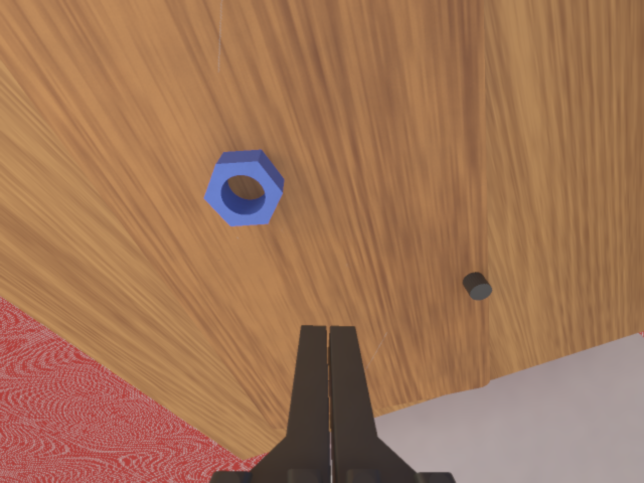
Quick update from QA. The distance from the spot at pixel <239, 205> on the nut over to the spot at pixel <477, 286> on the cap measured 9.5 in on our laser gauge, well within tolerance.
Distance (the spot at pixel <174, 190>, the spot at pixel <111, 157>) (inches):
2
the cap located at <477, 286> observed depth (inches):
13
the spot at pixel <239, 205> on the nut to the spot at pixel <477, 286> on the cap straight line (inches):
9.5
